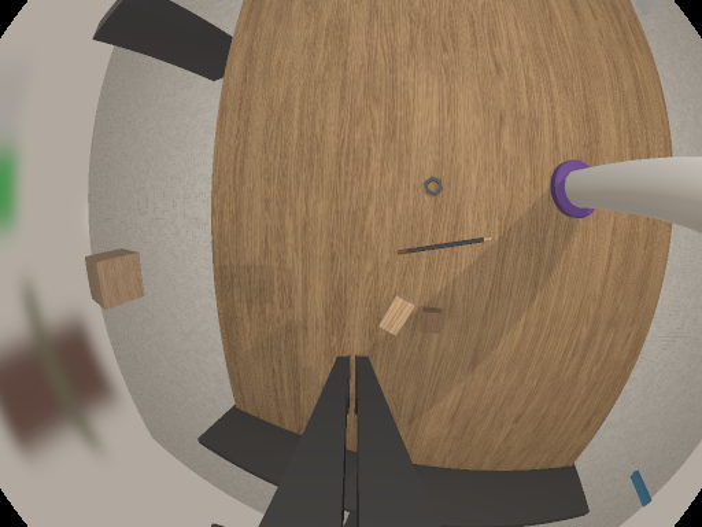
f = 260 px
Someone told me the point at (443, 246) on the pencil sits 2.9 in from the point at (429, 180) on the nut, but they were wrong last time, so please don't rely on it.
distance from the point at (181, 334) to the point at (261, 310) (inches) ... 77.7
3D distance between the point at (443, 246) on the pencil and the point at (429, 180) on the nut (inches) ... 3.9
